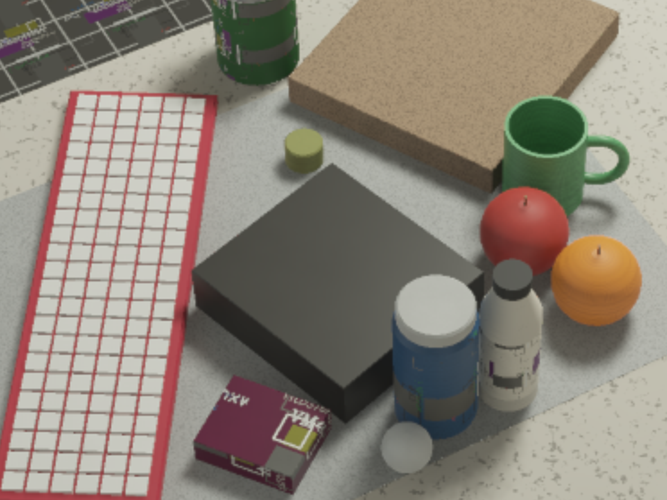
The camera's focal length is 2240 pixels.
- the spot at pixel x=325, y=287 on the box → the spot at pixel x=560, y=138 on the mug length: 0.26 m.
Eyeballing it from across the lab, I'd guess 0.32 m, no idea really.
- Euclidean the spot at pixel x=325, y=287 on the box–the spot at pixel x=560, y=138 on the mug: 0.26 m.
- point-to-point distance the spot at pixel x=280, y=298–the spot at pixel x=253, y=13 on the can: 0.28 m.
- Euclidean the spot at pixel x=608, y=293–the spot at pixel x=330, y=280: 0.22 m.
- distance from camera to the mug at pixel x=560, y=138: 1.9 m.
